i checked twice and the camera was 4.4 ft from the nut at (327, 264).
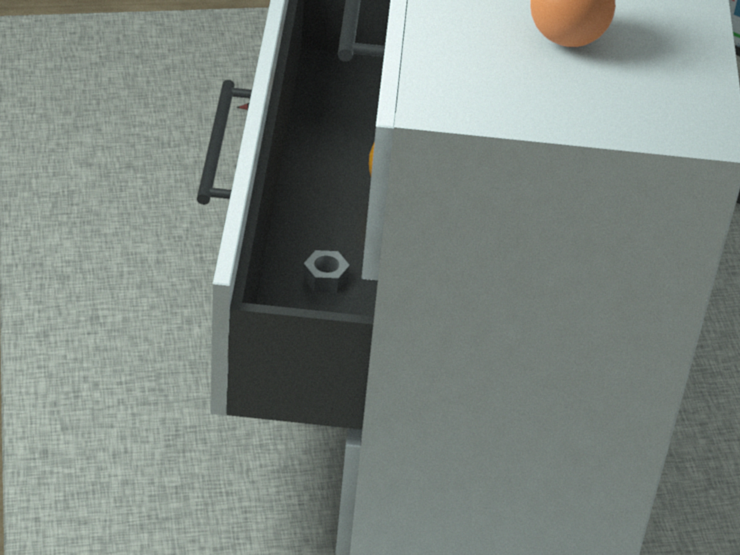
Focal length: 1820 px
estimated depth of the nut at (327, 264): 4.4 ft
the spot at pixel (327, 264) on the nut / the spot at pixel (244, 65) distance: 1.6 ft
